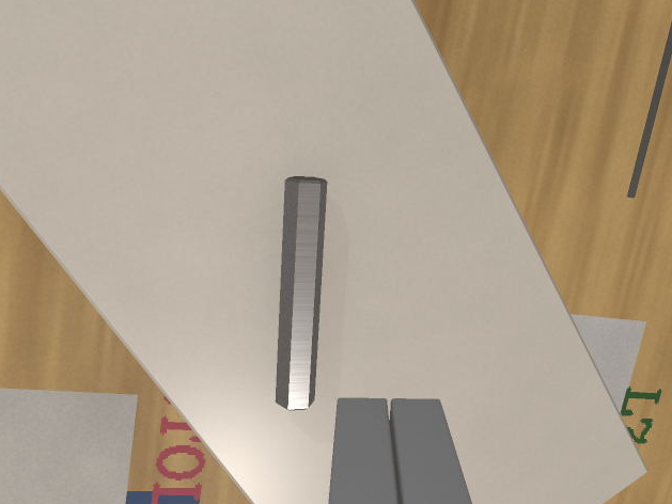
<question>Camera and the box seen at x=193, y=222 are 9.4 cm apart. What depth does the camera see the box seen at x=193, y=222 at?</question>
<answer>9.4 cm</answer>
